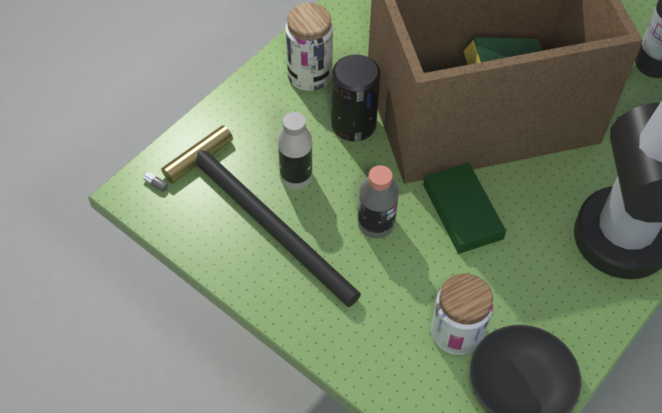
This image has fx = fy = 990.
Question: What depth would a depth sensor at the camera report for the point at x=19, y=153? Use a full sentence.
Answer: In camera coordinates, the point at x=19, y=153 has a depth of 218 cm.

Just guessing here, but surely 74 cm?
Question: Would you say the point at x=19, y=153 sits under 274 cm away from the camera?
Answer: Yep.

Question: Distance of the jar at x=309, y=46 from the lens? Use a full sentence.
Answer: The distance between the lens and the jar at x=309, y=46 is 140 cm.

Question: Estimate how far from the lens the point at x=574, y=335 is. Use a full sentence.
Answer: The camera is separated from the point at x=574, y=335 by 127 cm.

